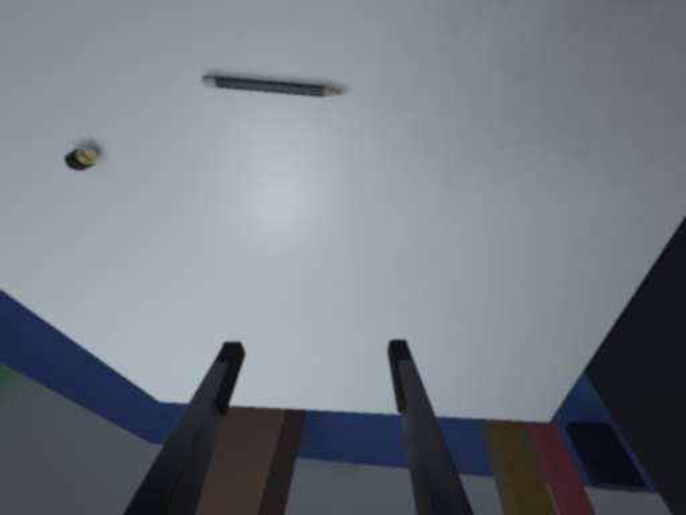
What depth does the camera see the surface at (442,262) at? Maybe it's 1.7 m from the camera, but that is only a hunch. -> Depth: 0.335 m.
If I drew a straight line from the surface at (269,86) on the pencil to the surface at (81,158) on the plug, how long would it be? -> Looks like 0.239 m.
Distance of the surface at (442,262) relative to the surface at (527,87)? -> It's about 0.192 m.
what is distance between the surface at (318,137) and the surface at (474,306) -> I get 0.314 m.
